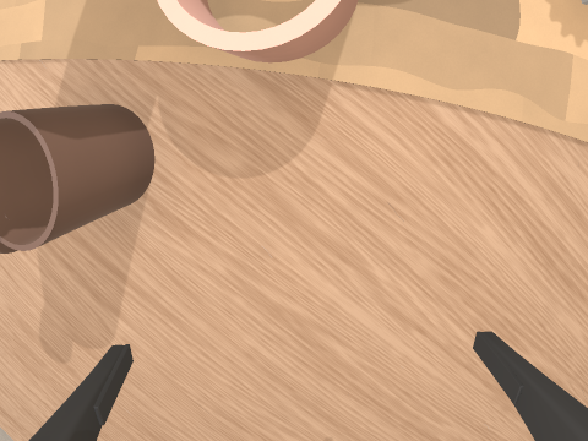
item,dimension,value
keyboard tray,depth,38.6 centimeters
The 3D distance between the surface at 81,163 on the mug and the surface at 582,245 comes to 26.9 centimeters.
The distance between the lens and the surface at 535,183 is 19.4 centimeters.
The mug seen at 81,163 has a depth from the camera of 16.3 centimeters.
